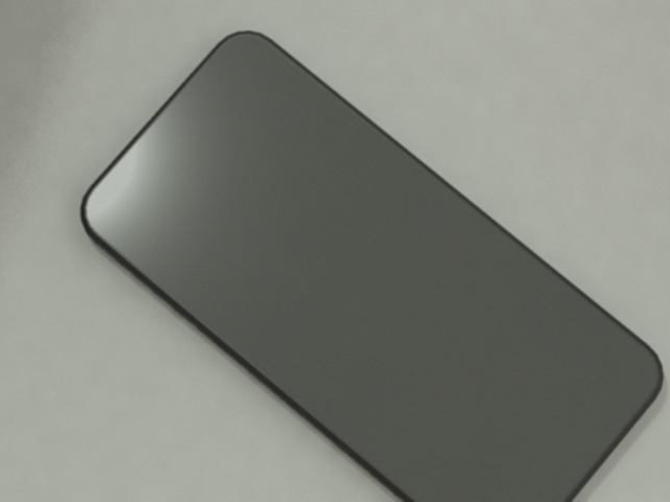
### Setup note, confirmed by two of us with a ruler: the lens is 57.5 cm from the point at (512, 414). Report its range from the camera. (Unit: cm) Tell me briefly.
57.5cm.

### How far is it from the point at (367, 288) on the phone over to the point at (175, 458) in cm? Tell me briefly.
6.9cm

